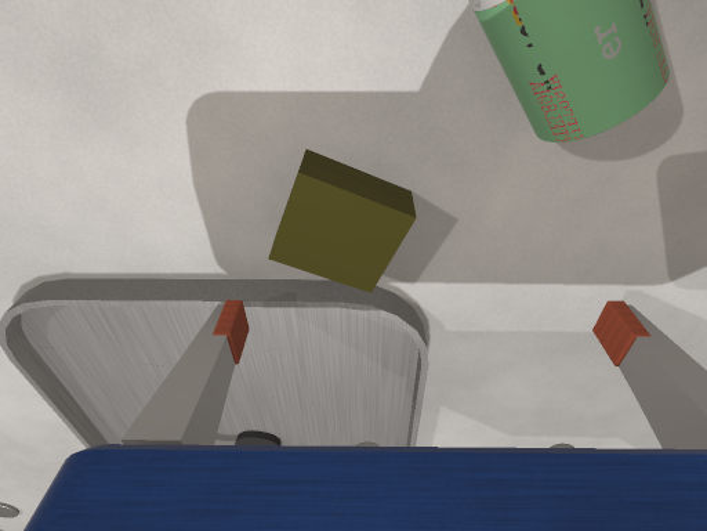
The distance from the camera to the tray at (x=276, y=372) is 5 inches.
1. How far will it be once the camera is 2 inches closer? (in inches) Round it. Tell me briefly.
Going by the figure you gave, it's 3 inches.
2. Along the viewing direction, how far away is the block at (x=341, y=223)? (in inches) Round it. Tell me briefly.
The range from the camera to the block at (x=341, y=223) is 3 inches.
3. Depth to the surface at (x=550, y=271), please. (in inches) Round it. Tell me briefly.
The distance from the camera to the surface at (x=550, y=271) is 4 inches.
